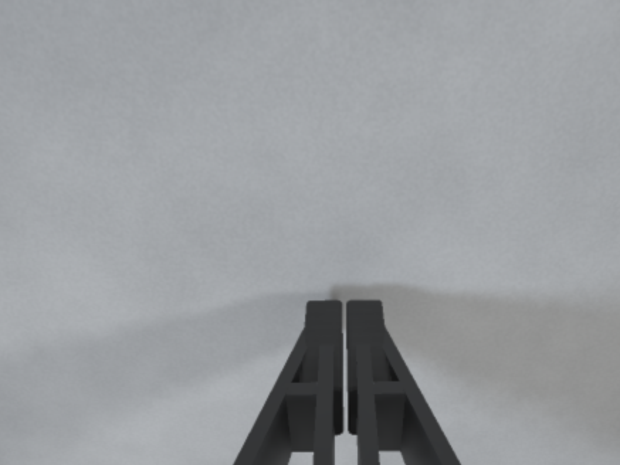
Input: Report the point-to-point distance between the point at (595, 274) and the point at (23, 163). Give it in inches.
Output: ~5 in
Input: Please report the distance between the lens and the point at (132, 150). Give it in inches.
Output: ~4 in
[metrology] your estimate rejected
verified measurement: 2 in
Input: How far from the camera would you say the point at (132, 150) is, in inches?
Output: 2 in
